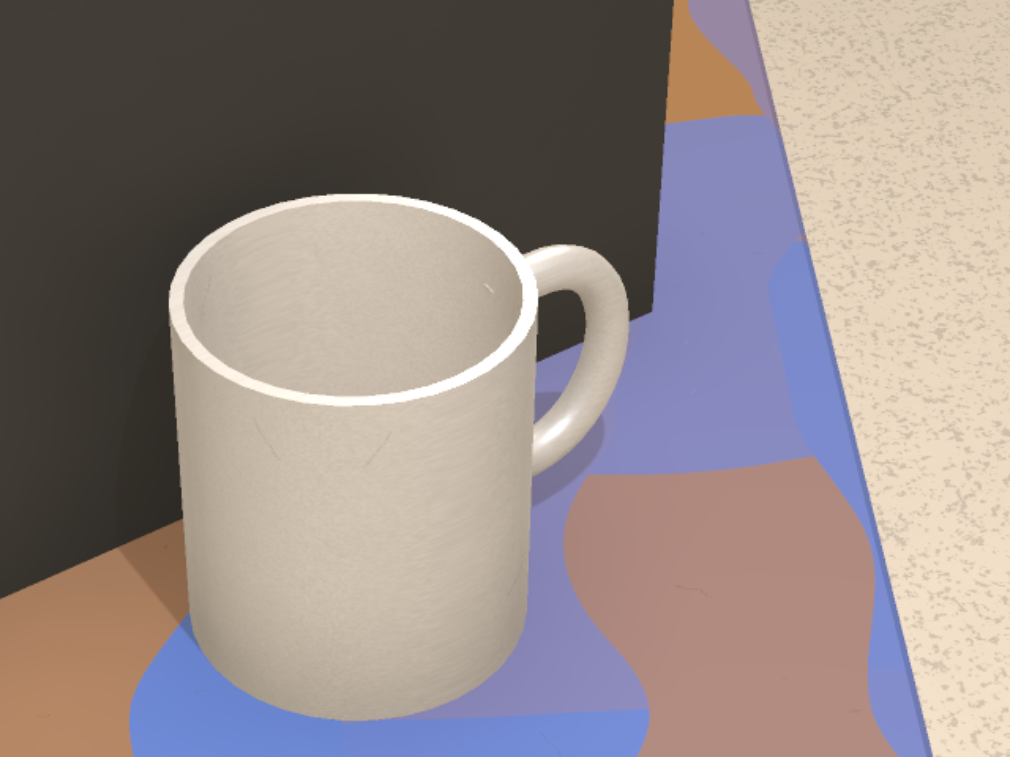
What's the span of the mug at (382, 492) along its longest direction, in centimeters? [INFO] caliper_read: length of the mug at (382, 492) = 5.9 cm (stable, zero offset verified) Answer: 5.9 cm.
